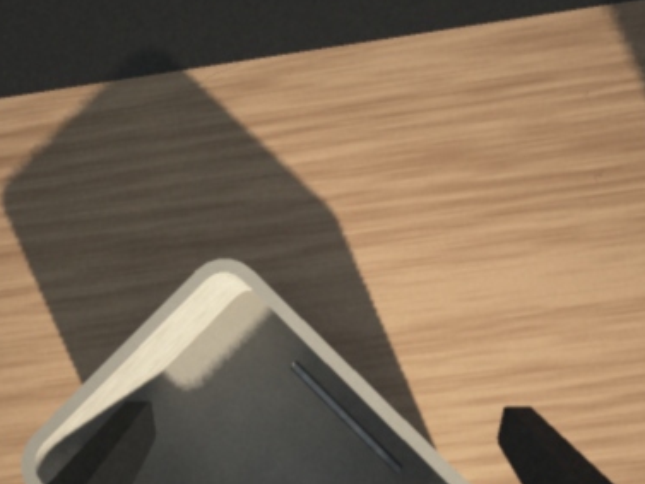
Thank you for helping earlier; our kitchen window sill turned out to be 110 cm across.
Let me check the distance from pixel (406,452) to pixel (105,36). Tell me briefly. The distance from pixel (406,452) to pixel (105,36) is 30.7 cm.
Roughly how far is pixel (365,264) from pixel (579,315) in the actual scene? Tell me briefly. Taking depth into account, pixel (365,264) and pixel (579,315) are 12.2 cm apart.
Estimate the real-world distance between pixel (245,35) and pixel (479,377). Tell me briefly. As the crow flies, pixel (245,35) to pixel (479,377) is 24.6 cm.
